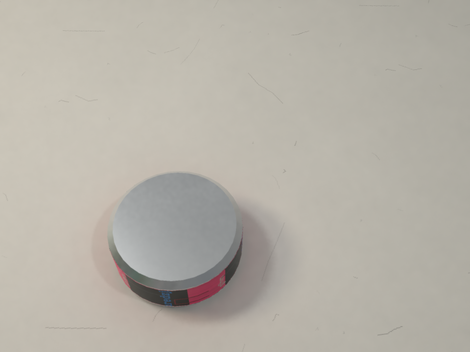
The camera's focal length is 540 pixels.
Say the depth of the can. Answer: 33.4 centimeters.
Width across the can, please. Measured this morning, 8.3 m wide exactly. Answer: That 8.3 m doesn't fit this picture. I'd estimate 8.3 centimeters.
